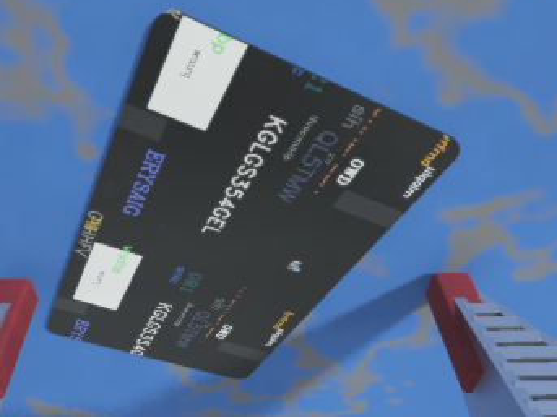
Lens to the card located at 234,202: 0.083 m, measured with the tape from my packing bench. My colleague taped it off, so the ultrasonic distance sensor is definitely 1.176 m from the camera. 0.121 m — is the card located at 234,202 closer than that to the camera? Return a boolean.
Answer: True
